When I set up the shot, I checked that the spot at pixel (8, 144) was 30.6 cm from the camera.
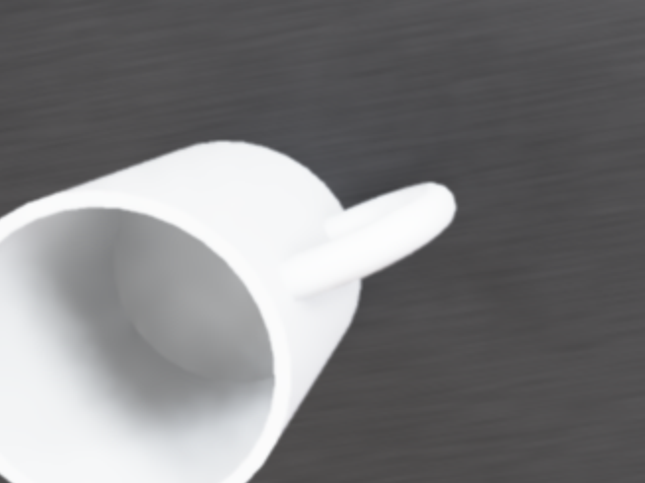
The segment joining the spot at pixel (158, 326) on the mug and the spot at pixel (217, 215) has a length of 9.5 cm.
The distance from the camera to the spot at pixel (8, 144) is 30.6 cm.
